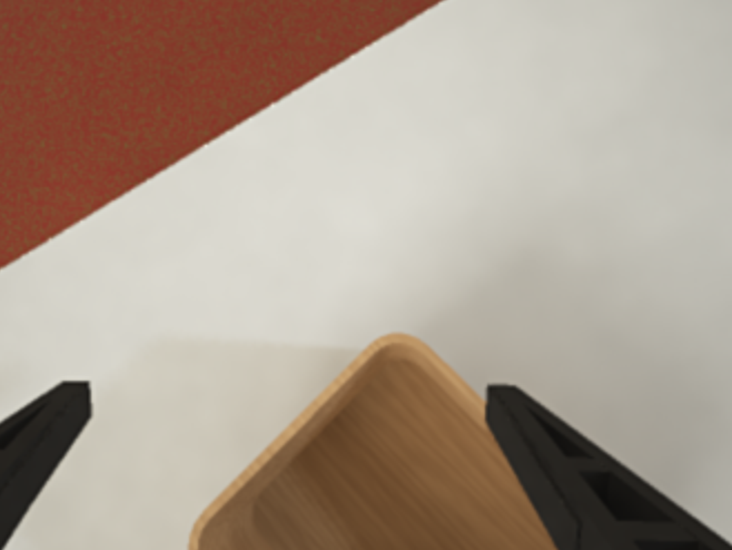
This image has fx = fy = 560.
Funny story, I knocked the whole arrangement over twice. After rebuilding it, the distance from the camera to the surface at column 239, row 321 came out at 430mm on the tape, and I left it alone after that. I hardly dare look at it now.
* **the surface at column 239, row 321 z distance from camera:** 430mm
